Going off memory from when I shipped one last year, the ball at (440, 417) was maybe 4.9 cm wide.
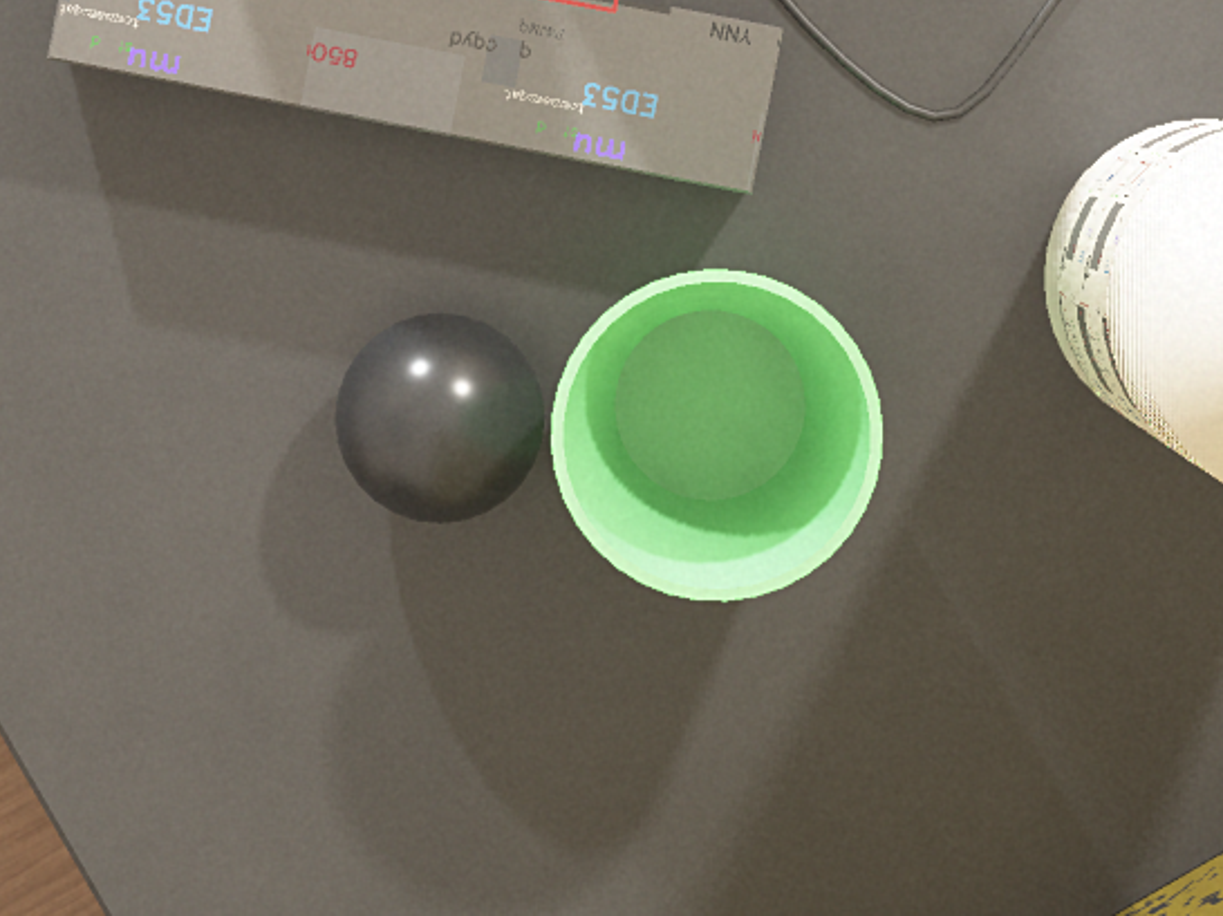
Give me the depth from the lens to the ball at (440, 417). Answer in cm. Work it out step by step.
Actual size ≈ 5.5 cm
Edges: (366, 492), (514, 344)
Apparent size = √((514 - 366)² + (492 - 344)²) = 209 px
Focal length ≈ 4220 px
Depth = focal length · actual size / apparent size = 4220 · 5.5 / 209 = 111.1 cm
